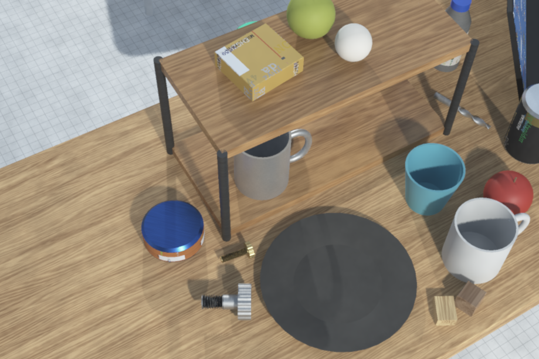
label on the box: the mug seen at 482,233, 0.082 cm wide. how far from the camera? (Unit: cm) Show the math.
0.082 cm can't be right, so I'll go by the picture.
Real span ≈ 8.2 cm
Edges: (450, 228), (508, 253)
Span in the image = √((508 - 450)² + (253 - 228)²) = 63 px
Focal length ≈ 820 px
Distance from the camera = focal length × real span / span in the image = 820 × 8.2 / 63 = 106.7 cm
